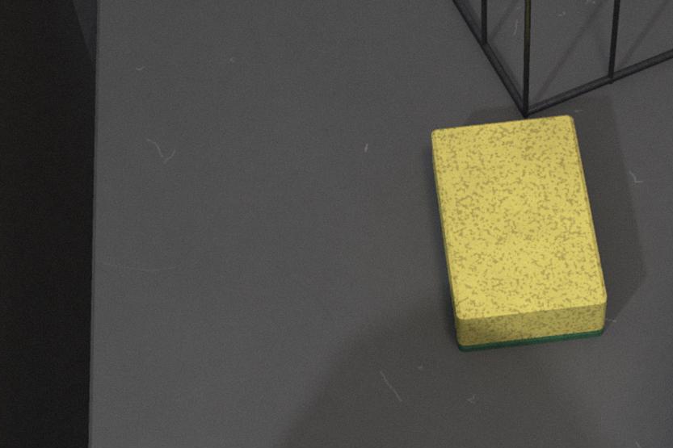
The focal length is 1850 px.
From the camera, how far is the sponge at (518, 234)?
Approx. 919 mm.
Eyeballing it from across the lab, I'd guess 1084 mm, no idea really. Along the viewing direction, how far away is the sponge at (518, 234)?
Approx. 919 mm.
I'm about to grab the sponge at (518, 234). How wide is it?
Approx. 75 mm.
